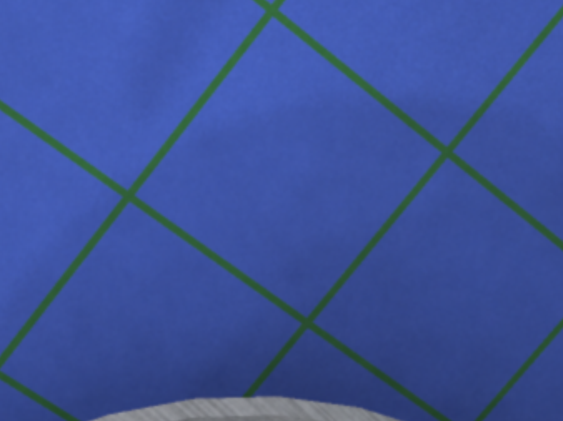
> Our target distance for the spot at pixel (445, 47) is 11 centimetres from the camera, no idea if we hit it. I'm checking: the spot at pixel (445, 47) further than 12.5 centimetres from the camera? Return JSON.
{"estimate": true}
